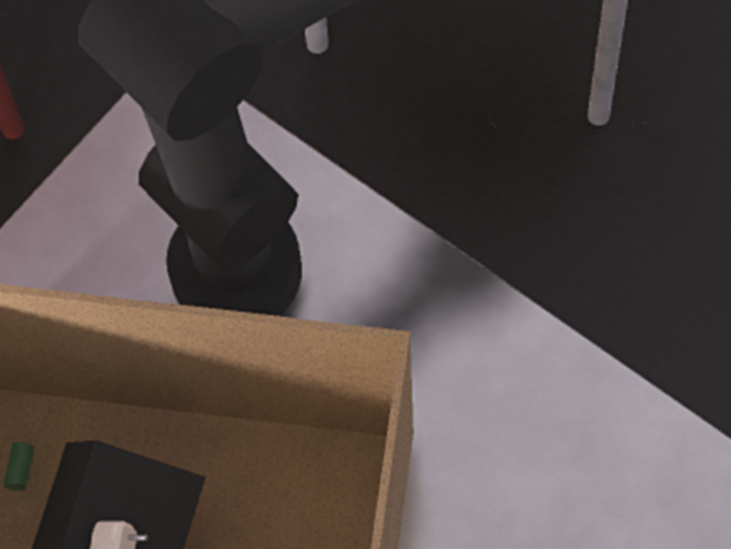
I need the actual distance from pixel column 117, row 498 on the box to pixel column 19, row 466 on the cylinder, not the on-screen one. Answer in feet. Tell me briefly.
The distance is about 0.5ft.
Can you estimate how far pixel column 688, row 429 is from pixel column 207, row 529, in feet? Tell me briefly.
Looks like 1.3ft.
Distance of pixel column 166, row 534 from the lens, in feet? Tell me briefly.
Roughly 5.3ft.
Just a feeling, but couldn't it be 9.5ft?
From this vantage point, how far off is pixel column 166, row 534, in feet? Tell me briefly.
5.3ft, roughly.
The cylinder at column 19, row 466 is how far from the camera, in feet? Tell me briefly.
Roughly 5.7ft from the viewpoint.
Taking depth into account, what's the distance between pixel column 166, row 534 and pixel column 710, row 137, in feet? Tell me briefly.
4.4ft or so.
